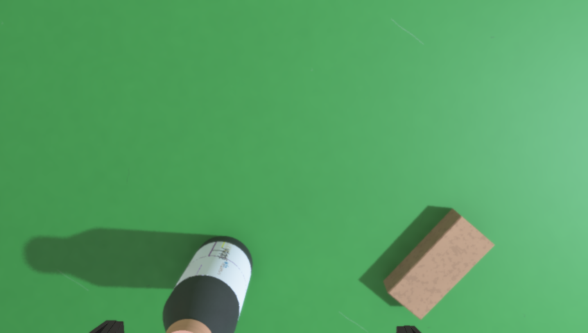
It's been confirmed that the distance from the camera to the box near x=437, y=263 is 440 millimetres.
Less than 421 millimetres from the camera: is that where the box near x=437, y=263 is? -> no
